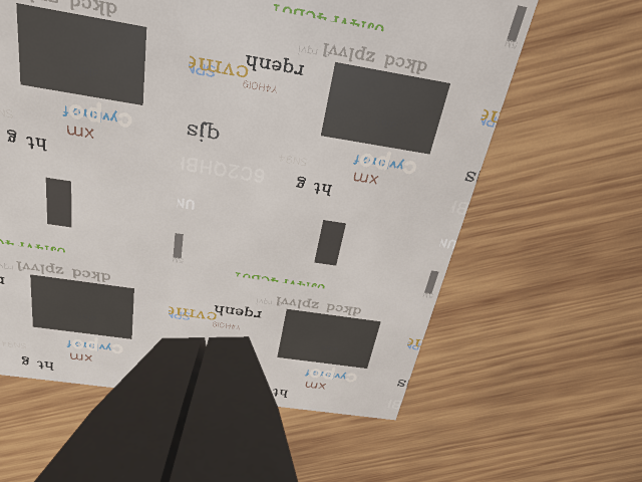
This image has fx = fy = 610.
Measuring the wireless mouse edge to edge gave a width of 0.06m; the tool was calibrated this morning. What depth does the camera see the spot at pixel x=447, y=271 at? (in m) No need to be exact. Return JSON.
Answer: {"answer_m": 0.26}
